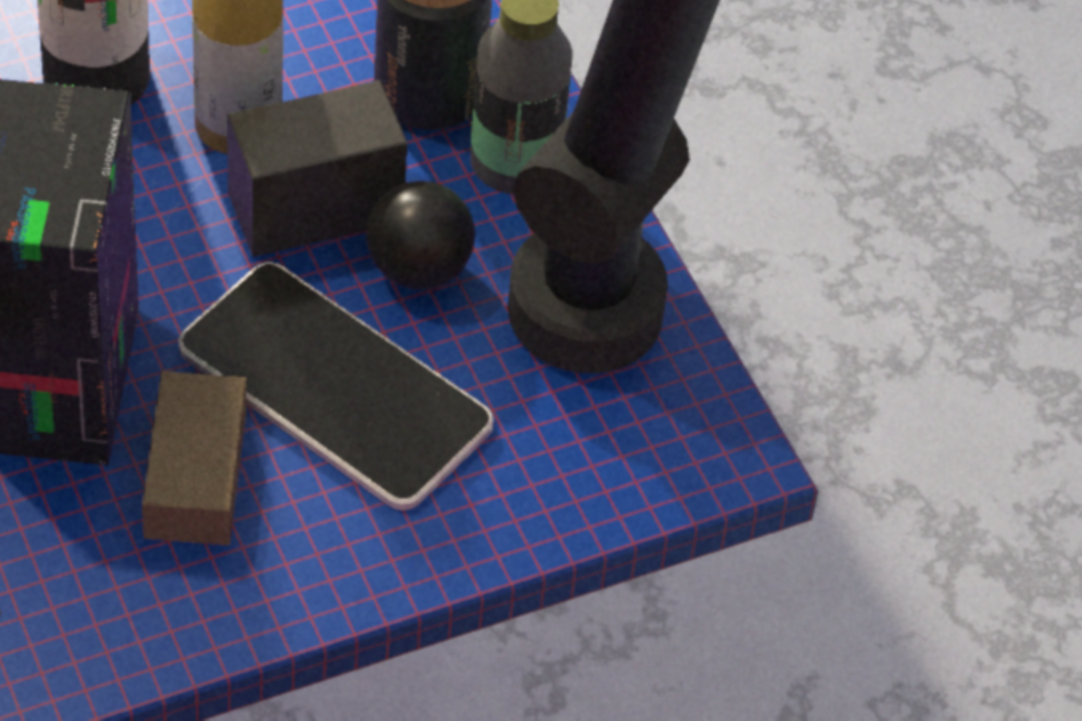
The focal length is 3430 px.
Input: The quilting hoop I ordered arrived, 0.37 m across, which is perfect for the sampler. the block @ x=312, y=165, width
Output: 0.1 m
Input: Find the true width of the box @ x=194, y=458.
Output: 0.04 m
